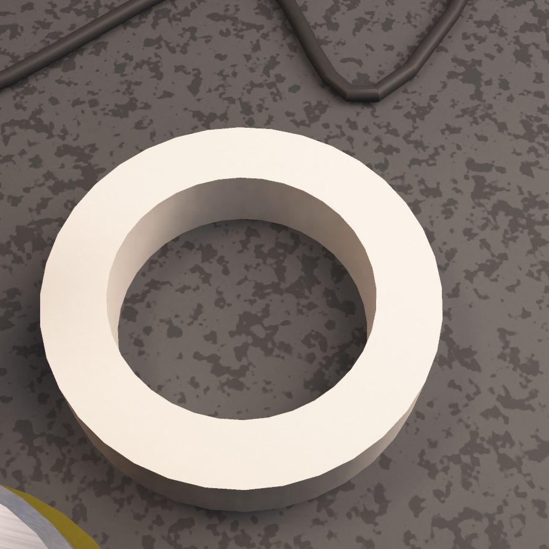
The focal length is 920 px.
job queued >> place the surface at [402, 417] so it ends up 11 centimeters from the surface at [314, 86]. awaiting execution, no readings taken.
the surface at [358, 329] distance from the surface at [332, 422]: 4.6 centimeters
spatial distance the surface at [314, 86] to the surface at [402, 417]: 13.1 centimeters
